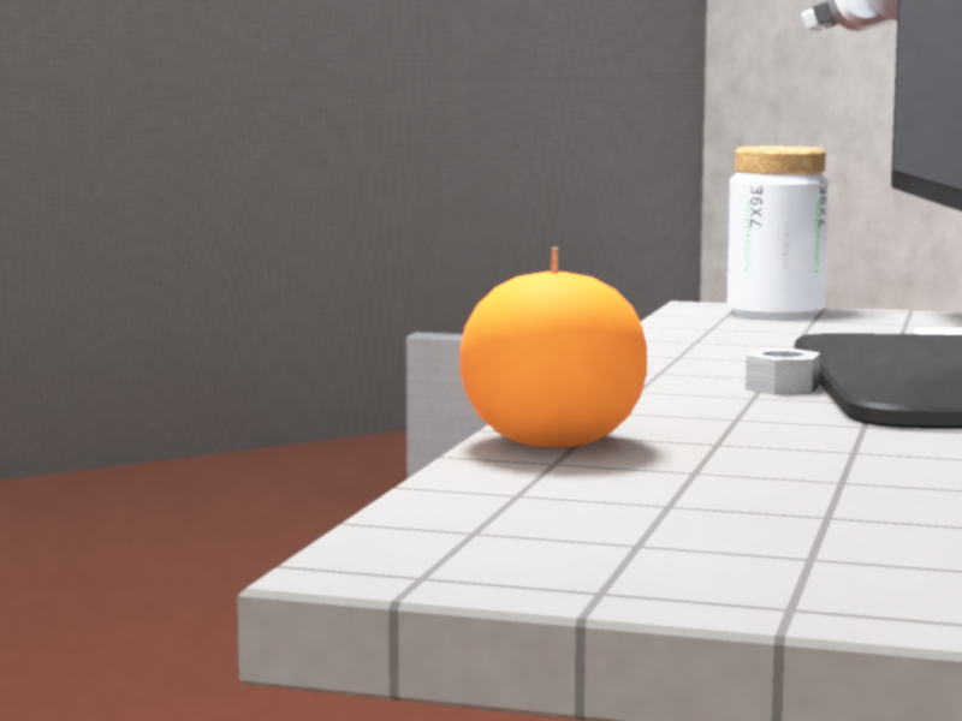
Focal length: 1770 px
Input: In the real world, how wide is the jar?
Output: 5.9 centimetres
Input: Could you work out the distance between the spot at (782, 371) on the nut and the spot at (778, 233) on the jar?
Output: 25.9 centimetres
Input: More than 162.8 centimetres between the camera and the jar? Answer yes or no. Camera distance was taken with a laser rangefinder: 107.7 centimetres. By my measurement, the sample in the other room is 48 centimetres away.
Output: no
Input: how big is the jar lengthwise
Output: 10.5 centimetres
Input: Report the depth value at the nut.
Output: 83.5 centimetres
